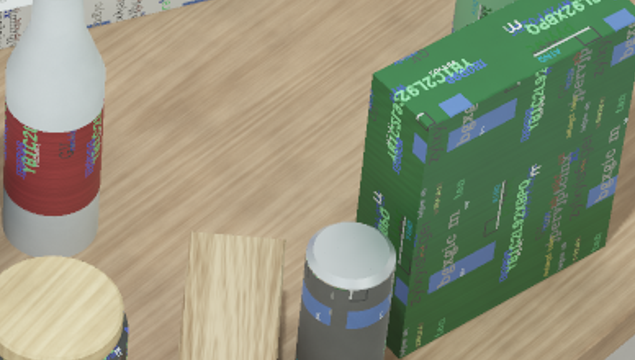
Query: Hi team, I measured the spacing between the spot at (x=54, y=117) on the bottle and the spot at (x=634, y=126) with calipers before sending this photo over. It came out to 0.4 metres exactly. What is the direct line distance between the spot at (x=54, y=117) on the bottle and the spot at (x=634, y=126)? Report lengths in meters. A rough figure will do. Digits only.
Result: 0.4
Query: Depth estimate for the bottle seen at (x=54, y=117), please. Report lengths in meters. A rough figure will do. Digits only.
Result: 2.5
